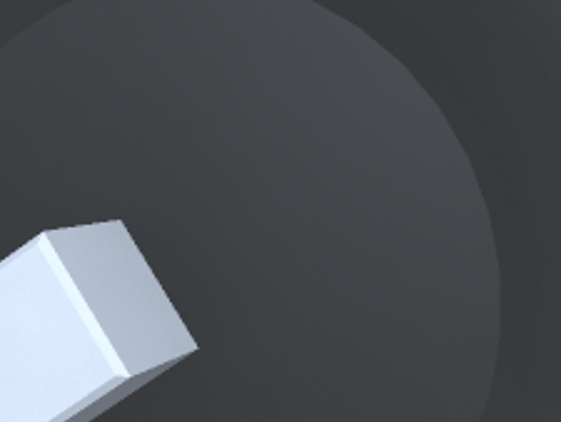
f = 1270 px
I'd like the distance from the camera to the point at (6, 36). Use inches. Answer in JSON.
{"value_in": 9.9}
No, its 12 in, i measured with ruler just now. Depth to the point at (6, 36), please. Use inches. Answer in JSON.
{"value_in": 12}
